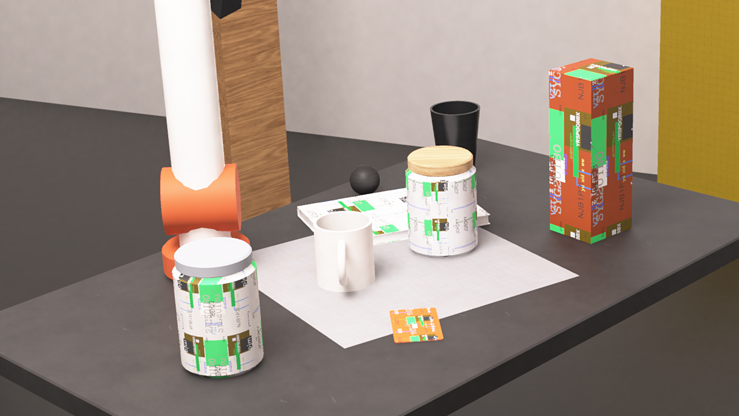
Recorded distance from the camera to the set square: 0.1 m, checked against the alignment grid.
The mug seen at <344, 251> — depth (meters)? 1.8 m.
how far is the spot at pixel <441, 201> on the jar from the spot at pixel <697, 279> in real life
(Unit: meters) 0.3 m.
